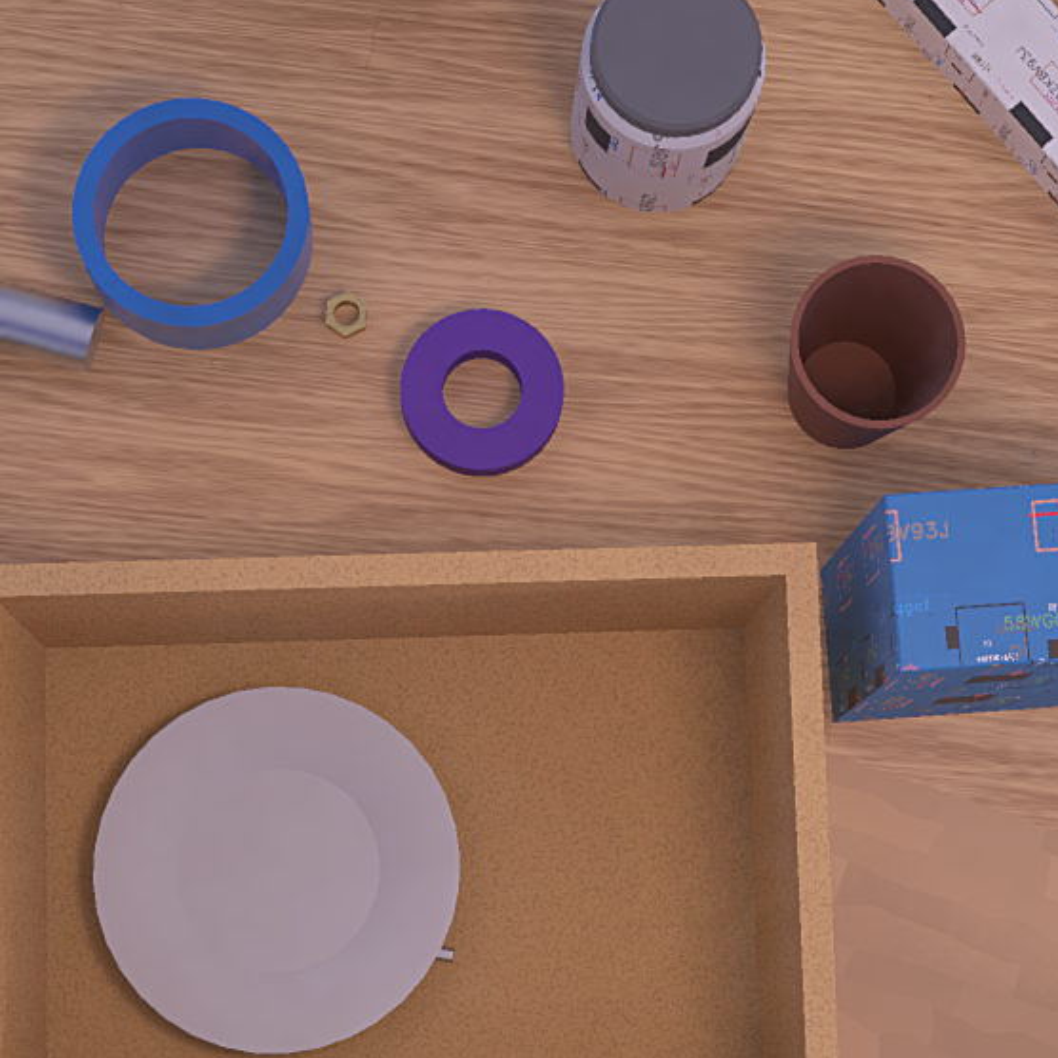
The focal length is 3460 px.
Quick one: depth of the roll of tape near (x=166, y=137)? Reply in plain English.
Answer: The distance from the camera to the roll of tape near (x=166, y=137) is 1.39 meters.
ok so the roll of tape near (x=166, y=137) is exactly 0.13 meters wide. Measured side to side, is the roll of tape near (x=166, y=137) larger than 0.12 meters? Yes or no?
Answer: Yes
